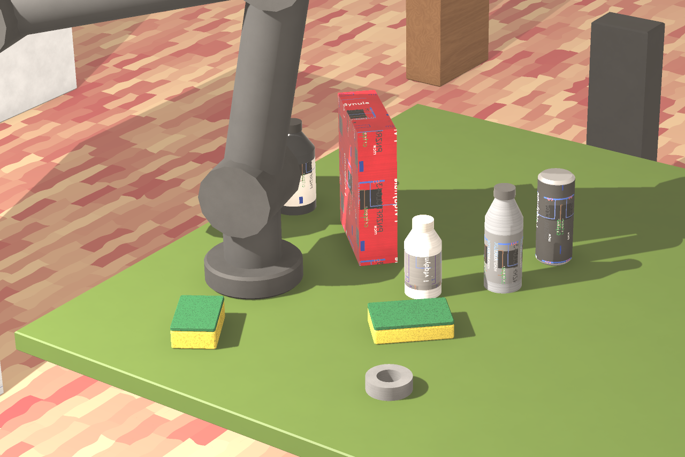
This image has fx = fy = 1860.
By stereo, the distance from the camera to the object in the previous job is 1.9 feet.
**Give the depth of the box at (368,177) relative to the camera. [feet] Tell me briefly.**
The depth is 8.6 feet.

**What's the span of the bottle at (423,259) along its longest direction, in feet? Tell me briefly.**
0.4 feet or so.

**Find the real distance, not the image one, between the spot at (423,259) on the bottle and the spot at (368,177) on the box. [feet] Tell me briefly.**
About 0.5 feet apart.

